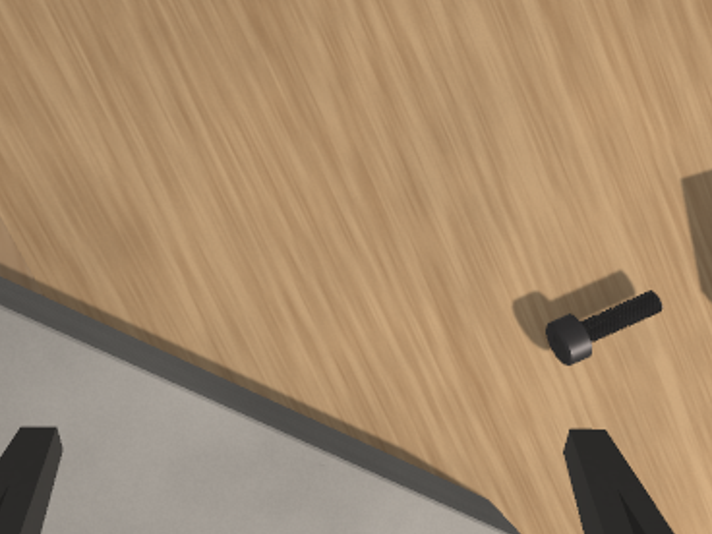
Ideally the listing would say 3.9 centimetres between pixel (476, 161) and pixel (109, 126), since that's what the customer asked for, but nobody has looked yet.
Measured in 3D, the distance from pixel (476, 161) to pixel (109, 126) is 11.3 centimetres.
